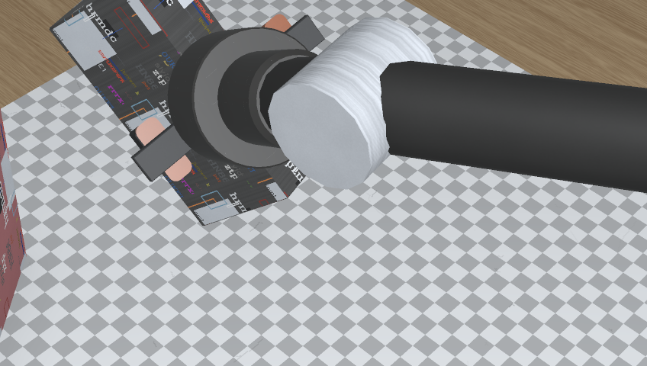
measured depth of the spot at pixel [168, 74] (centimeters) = 76.8
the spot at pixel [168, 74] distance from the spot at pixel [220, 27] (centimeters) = 4.4
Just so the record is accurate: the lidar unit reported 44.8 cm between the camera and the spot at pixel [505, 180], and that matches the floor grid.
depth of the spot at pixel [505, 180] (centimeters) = 44.8
